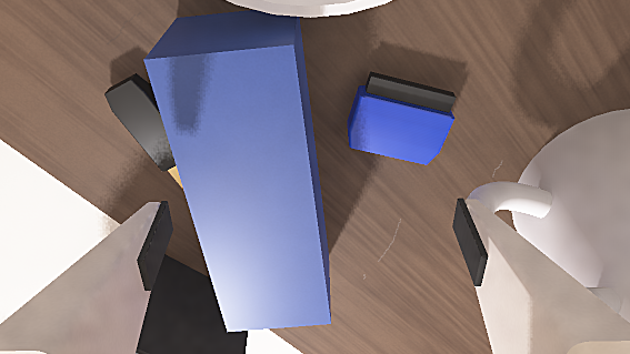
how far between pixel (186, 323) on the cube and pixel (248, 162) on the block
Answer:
about 8.6 centimetres
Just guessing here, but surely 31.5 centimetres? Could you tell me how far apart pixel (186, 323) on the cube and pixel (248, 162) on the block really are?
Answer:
about 8.6 centimetres
